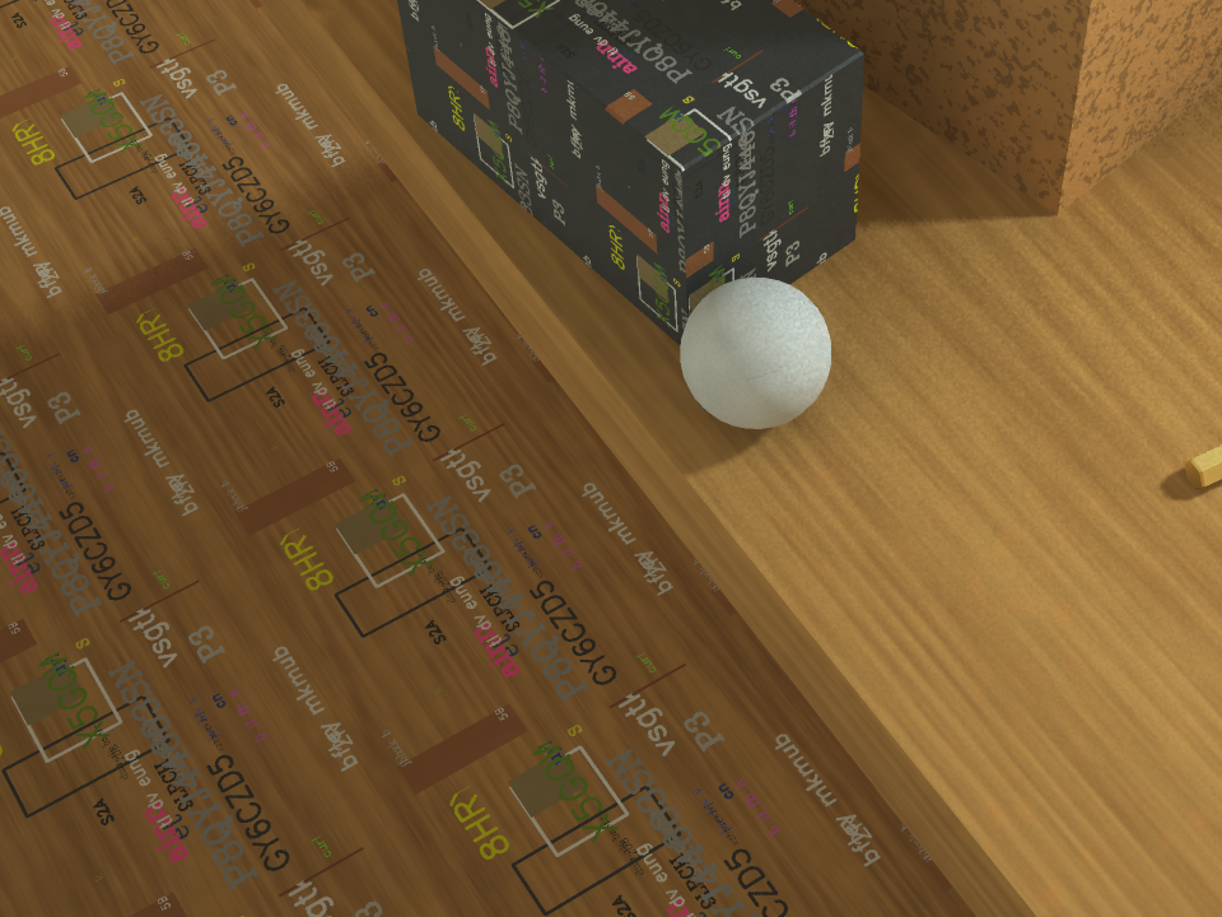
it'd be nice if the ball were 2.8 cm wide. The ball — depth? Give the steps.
Physical span ≈ 3.9 cm
Edges: (680, 353), (830, 353)
Span in pixels = 830 − 680 = 150 px
Focal length ≈ 2190 px
Depth = focal length × physical span / span in pixels = 2190 × 3.9 / 150 = 56.9 cm
